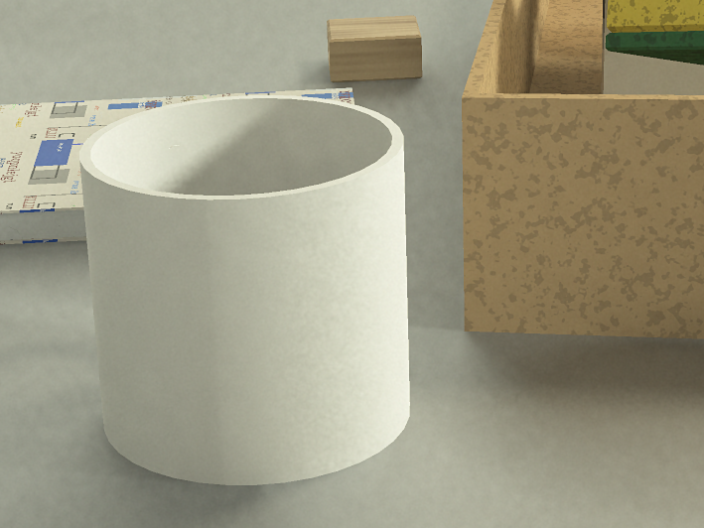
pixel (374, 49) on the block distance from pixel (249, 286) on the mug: 36.7cm.
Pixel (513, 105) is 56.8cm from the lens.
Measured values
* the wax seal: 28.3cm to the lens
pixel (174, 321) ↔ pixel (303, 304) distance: 3.4cm.
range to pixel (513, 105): 56.8cm.
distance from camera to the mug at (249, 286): 48.9cm.
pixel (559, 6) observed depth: 94cm.
